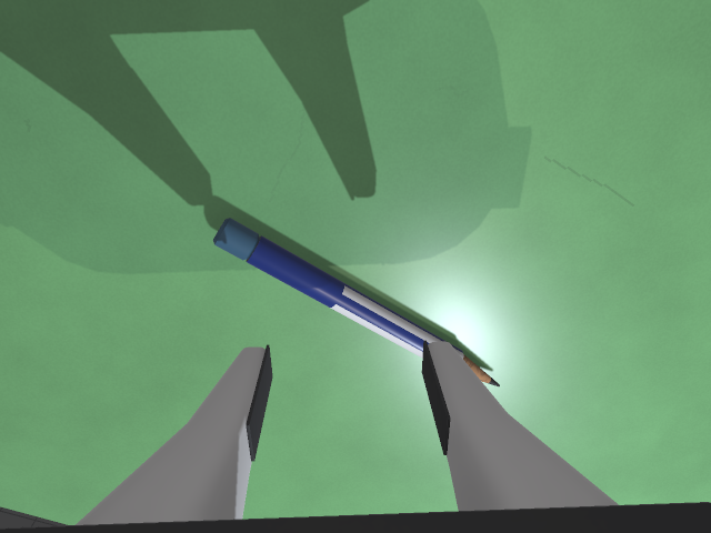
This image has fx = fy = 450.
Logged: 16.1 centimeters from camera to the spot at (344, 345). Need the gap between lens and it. 16.1 centimeters
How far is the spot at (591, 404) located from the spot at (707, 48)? 13 centimeters
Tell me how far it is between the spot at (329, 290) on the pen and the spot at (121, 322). 7.3 centimeters
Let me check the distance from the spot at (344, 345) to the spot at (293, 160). 6.9 centimeters
